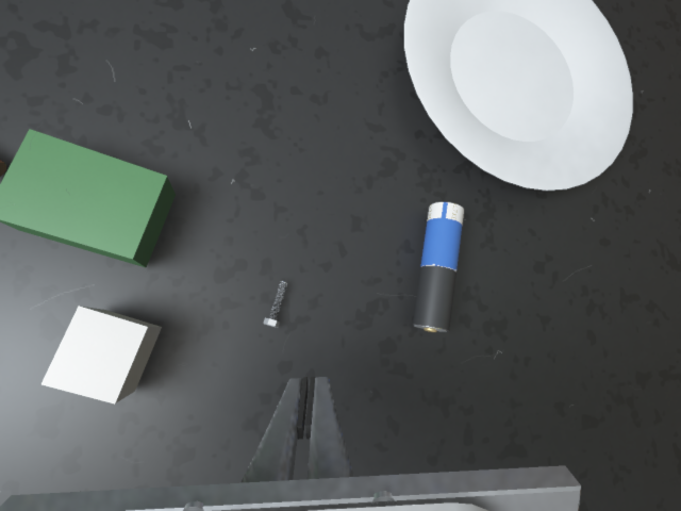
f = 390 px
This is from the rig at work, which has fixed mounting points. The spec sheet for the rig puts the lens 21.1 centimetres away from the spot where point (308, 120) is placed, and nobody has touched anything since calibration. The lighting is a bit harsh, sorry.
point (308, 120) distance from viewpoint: 21.1 centimetres
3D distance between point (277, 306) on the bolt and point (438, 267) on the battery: 8.2 centimetres
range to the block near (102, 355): 14.2 centimetres
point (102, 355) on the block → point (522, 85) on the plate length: 26.9 centimetres
